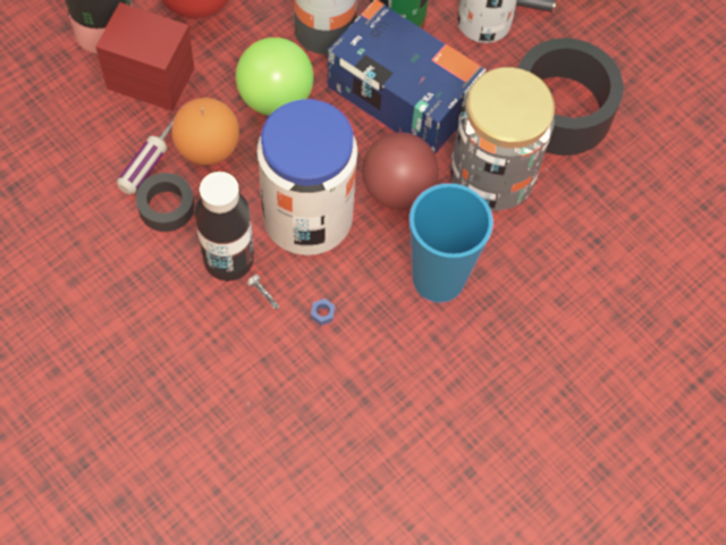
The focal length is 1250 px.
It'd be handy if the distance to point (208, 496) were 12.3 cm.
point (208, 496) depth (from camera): 102.8 cm
